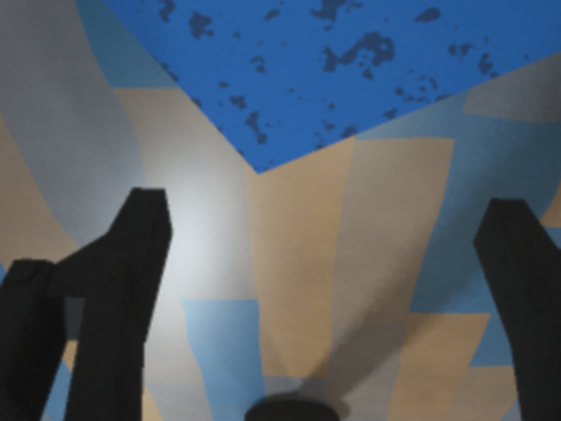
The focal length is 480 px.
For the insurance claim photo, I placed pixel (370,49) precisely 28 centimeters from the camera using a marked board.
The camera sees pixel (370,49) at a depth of 28 centimeters.
